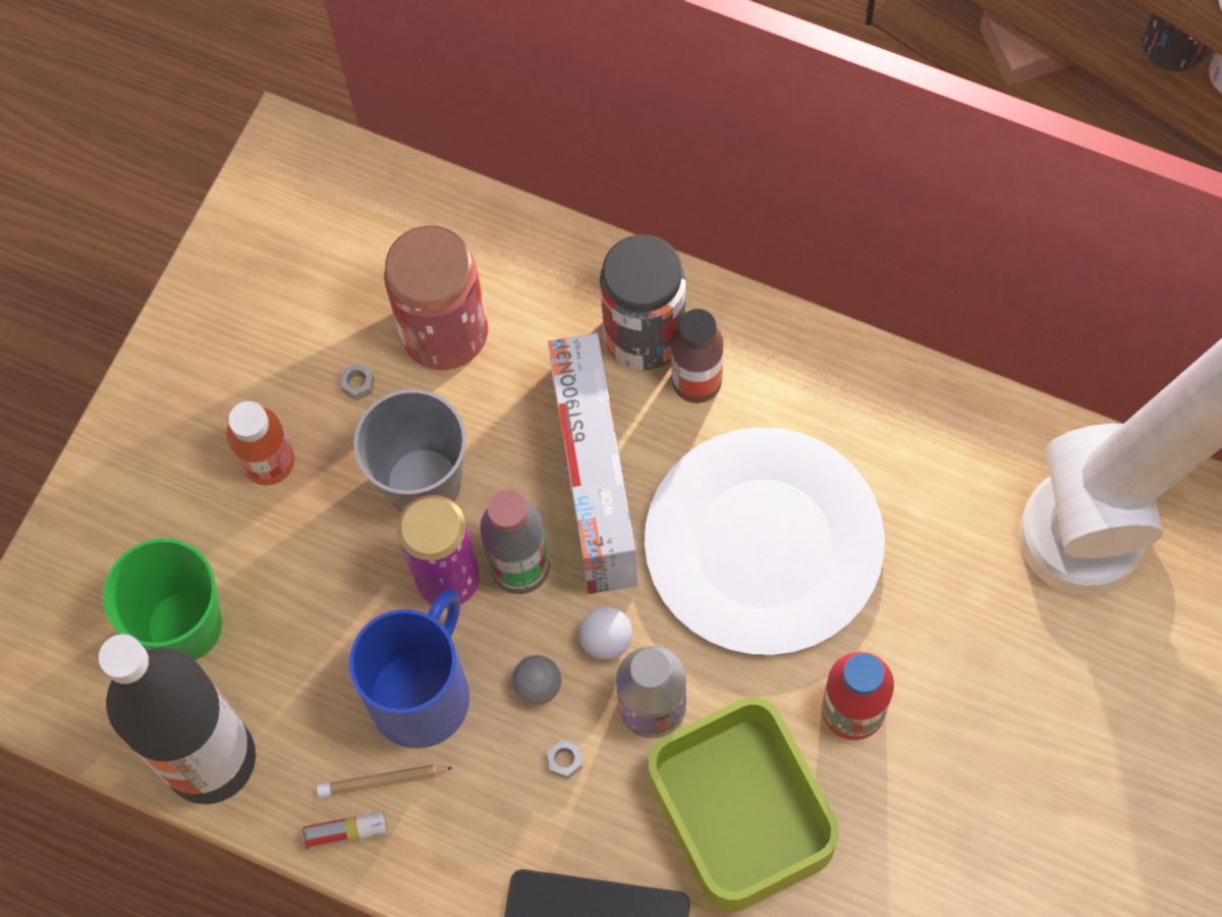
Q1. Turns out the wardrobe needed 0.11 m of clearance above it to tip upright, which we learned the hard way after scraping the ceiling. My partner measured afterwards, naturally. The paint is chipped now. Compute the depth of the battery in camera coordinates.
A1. 1.77 m

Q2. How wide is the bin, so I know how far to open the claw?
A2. 0.12 m

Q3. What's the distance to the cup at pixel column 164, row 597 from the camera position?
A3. 1.85 m

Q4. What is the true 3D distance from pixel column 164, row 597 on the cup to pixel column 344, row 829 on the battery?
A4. 0.25 m

